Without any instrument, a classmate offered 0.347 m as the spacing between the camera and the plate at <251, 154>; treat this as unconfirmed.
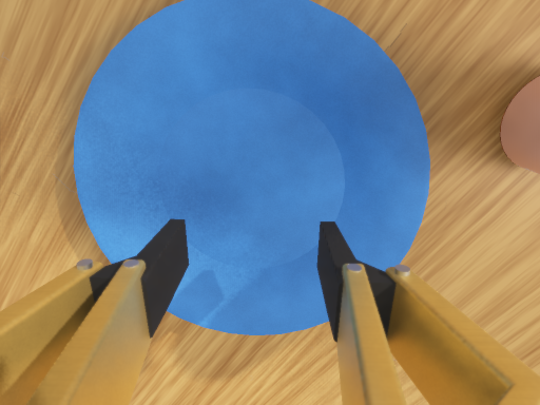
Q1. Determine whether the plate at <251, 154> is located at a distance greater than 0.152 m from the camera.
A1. yep

